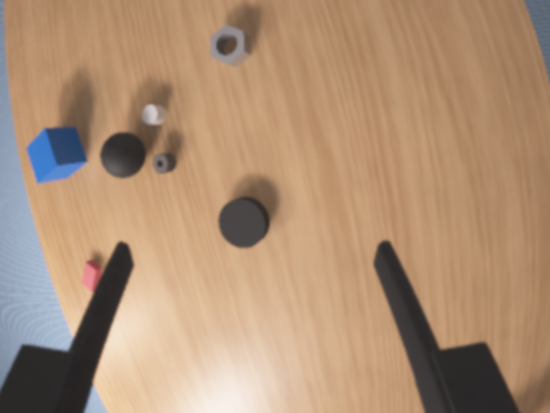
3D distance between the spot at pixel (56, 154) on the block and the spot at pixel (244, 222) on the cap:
10.7 inches
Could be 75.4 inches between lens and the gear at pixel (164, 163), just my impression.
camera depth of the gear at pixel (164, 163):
15.2 inches
